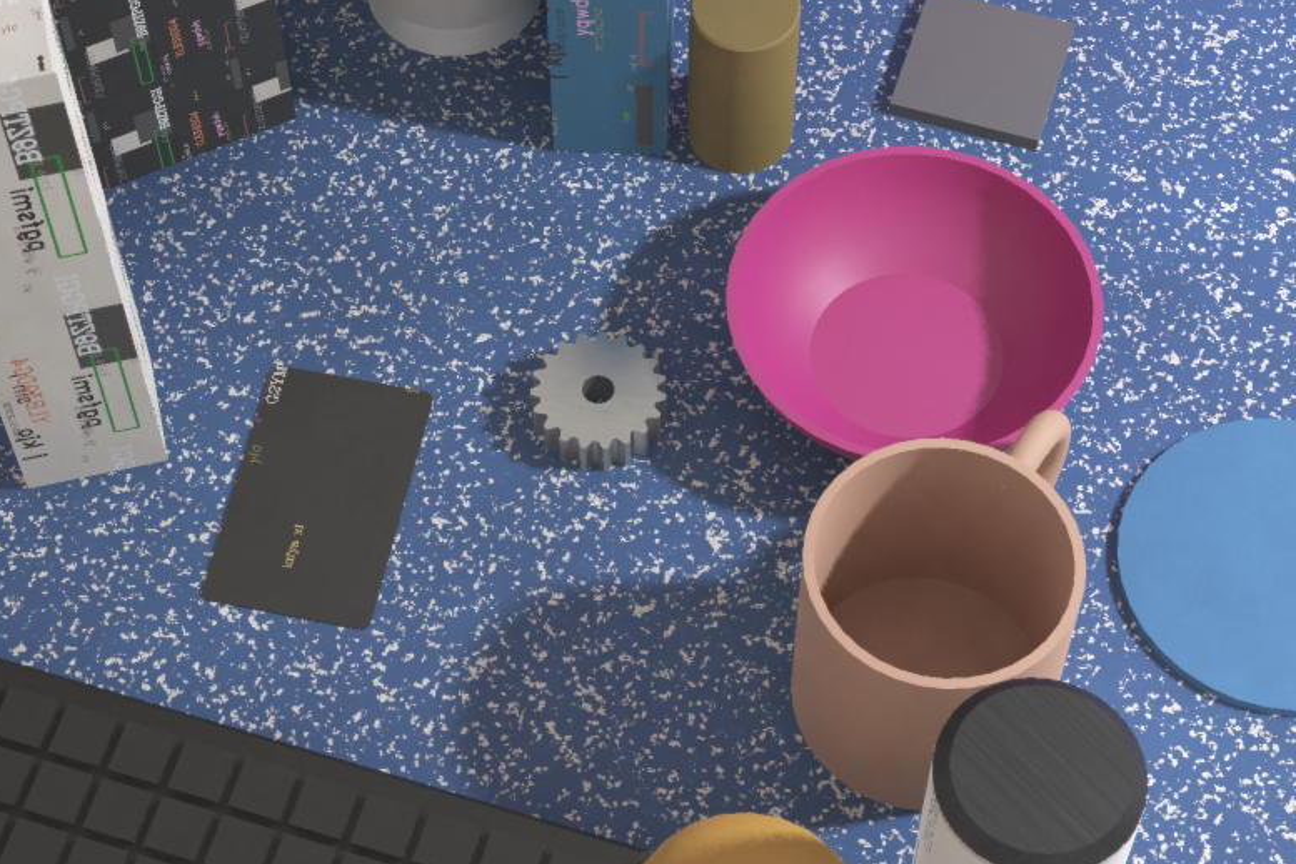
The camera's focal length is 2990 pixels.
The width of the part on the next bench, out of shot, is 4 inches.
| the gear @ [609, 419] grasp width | 1.7 inches |
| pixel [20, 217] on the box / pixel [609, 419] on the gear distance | 8.2 inches |
